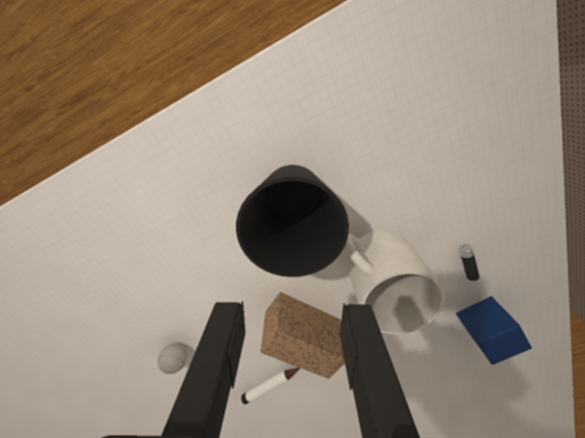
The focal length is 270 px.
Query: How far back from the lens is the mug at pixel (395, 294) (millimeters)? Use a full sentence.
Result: The mug at pixel (395, 294) has a depth from the camera of 321 mm.
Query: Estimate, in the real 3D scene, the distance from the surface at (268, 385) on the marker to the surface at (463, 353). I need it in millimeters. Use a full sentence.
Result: A straight line from the surface at (268, 385) on the marker to the surface at (463, 353) would be 310 mm long.
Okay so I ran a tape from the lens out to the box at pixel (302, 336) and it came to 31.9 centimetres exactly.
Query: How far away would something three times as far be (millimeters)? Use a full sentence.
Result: Going by the figure you gave, it's 957 mm.
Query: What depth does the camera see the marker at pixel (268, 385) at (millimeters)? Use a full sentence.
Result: Relative to the camera, the marker at pixel (268, 385) sits at a depth of 433 mm.
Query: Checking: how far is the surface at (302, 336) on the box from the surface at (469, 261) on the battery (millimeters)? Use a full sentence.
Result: In the real scene, the surface at (302, 336) on the box and the surface at (469, 261) on the battery are separated by 226 mm, point to point.
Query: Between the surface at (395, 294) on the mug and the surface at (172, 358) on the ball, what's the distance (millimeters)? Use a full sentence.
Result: Going straight from the surface at (395, 294) on the mug to the surface at (172, 358) on the ball covers 322 mm.
